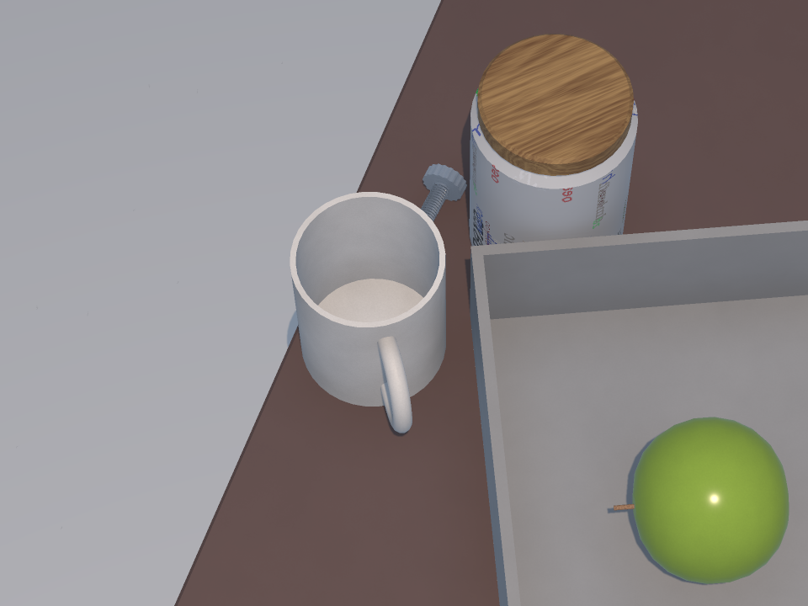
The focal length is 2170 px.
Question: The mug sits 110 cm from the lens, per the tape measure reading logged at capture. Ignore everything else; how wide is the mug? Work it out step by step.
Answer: Distance = 110.0 cm, as given
Edge pixels: (296, 312), (445, 312)
Apparent size = 445 - 296 = 149 px
Actual size = distance * apparent size / focal length = 110.0 * 149 / 2170 = 7.6 cm
